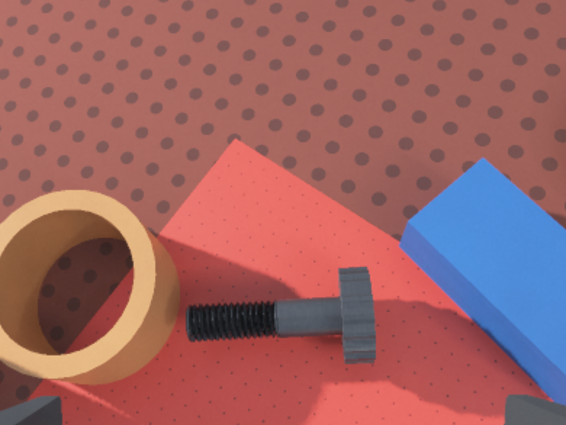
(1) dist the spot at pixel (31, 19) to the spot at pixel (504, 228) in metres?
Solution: 0.337 m
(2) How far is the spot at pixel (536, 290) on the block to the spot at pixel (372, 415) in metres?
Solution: 0.1 m
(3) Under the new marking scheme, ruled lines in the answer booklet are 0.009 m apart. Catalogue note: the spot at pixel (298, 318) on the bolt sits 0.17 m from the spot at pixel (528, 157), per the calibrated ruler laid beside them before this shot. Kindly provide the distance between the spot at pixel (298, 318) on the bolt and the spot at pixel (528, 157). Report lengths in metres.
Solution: 0.17 m
